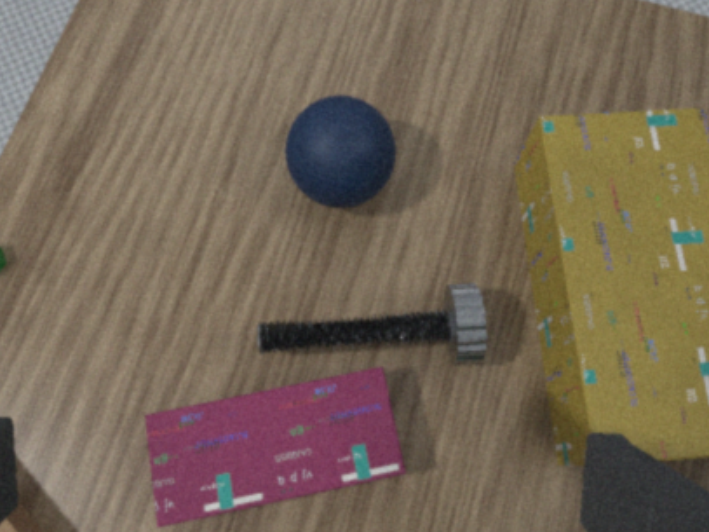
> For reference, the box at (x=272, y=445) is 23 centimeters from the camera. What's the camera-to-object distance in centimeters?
23
